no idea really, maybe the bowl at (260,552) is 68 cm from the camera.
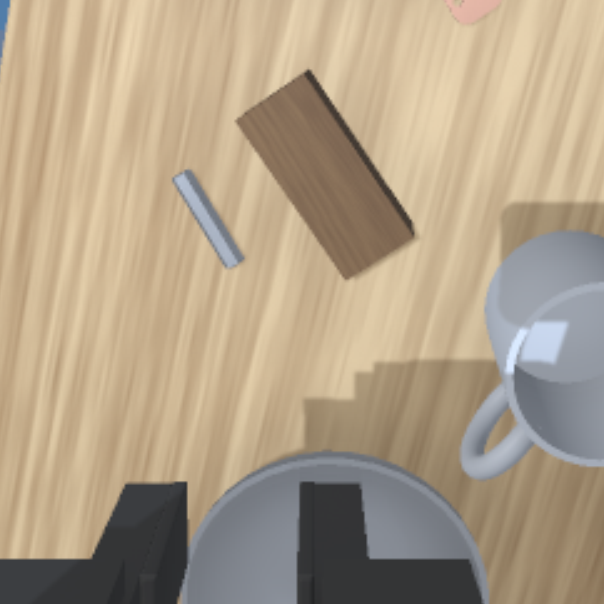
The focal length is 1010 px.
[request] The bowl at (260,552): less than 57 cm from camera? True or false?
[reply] True.
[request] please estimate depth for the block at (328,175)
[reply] ~41.1 cm.
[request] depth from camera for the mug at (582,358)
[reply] ~45.2 cm.
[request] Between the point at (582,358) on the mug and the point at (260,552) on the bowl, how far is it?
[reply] ~17.8 cm.
